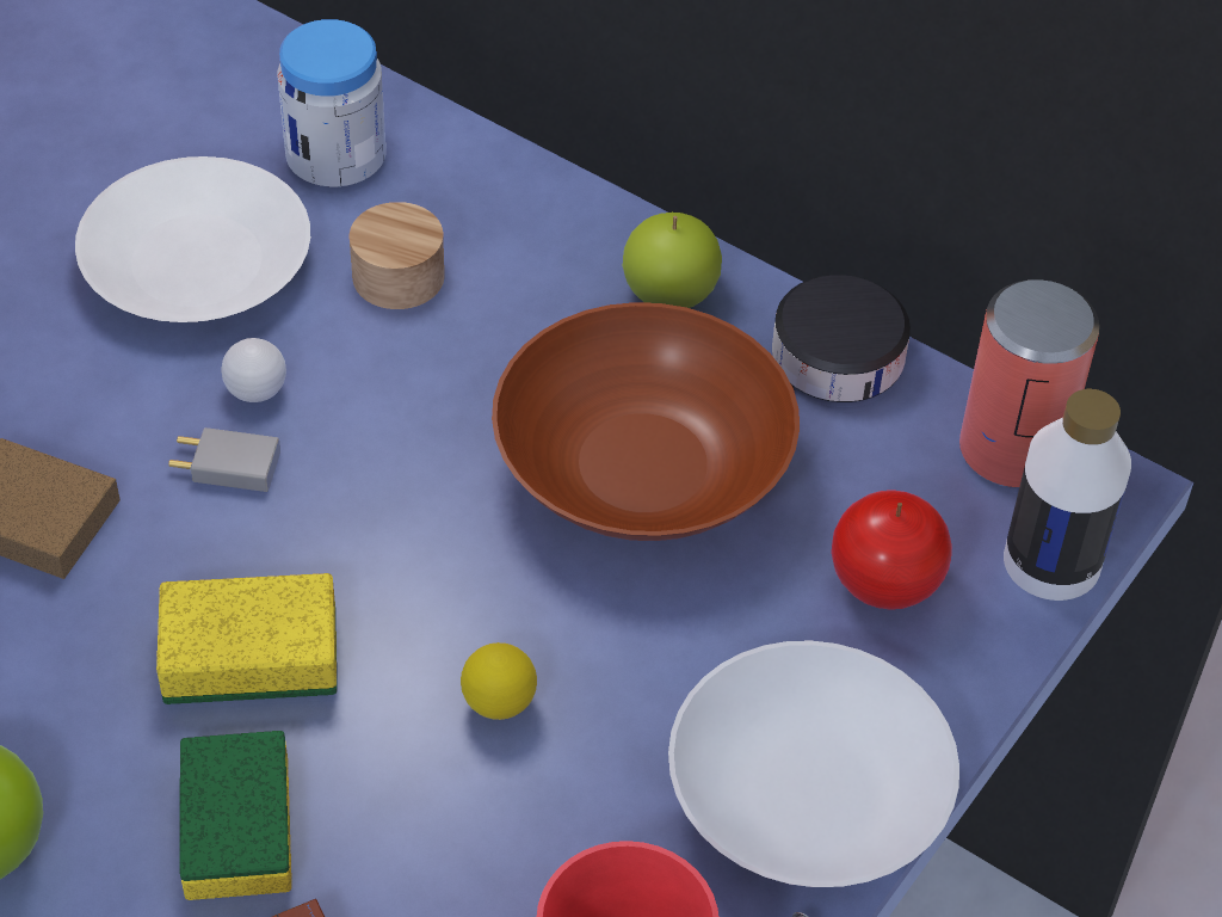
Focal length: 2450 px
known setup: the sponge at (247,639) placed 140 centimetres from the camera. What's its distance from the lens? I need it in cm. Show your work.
Depth: about 140.0 cm, as given
There's nothing to calculate: the depth is 140.0 cm.
